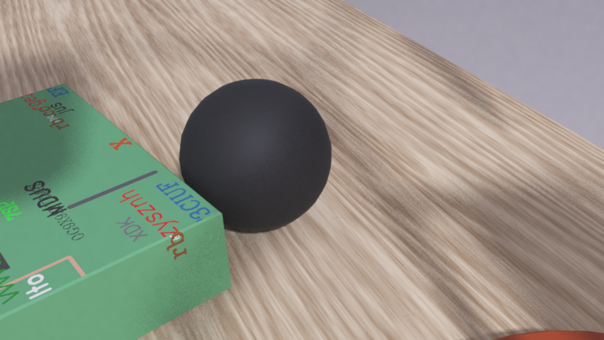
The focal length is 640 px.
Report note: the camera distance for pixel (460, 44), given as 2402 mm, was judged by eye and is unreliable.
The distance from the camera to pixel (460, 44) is 2796 mm.
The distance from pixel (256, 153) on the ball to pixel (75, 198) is 73 mm.
